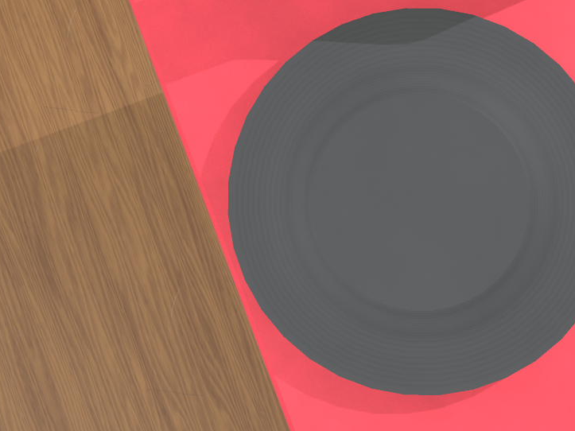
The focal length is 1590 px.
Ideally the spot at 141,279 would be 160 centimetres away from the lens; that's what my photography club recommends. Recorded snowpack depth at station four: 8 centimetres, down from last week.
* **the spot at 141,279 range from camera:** 157.4 centimetres.
